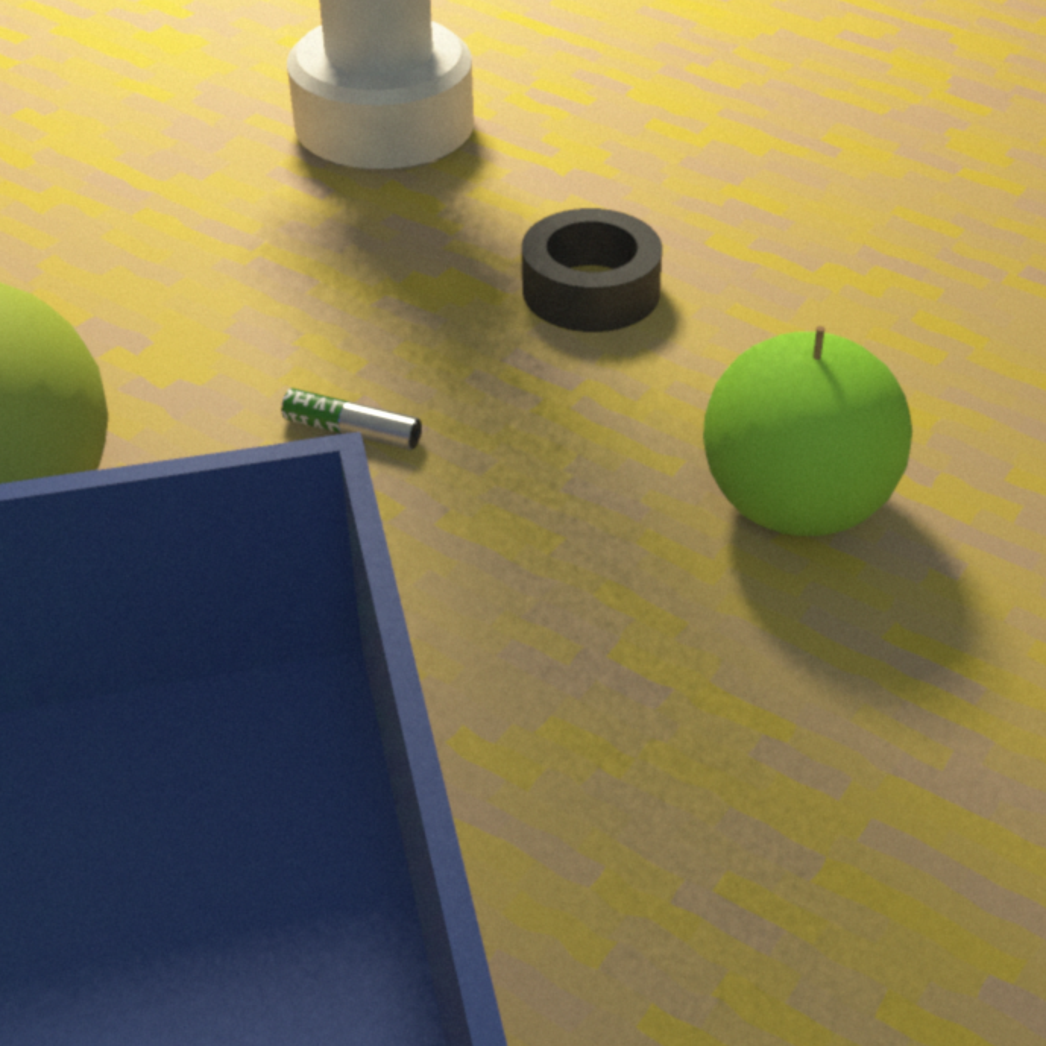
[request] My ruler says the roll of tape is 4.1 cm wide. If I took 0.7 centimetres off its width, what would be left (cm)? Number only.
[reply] 3.4
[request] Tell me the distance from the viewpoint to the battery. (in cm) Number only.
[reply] 46.2
